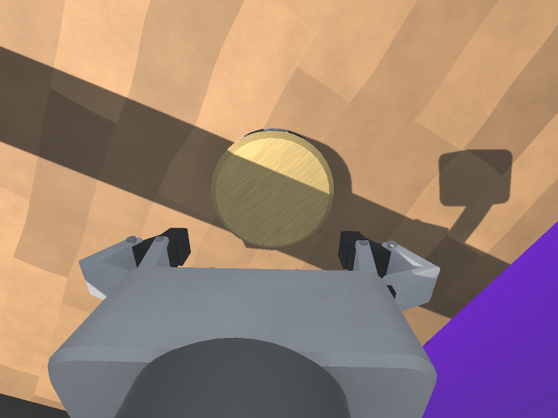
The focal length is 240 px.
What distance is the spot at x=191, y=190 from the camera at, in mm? about 197 millimeters
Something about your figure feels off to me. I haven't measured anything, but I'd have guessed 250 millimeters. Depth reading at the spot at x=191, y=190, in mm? about 197 millimeters
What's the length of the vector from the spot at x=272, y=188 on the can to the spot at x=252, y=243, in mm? about 46 millimeters
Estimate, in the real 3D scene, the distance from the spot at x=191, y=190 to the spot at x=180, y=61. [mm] about 91 millimeters
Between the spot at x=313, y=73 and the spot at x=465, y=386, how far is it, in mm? about 2260 millimeters
